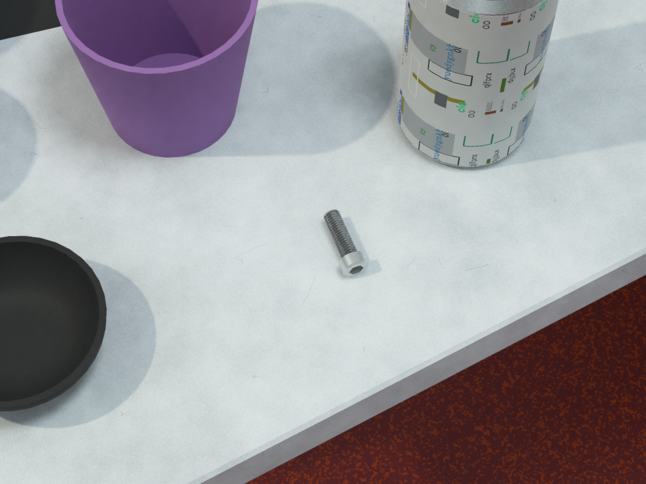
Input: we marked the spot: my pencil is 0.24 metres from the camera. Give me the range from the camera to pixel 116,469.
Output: approx. 0.62 metres
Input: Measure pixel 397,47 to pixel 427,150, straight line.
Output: approx. 0.07 metres
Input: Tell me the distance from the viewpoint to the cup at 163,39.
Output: approx. 0.72 metres
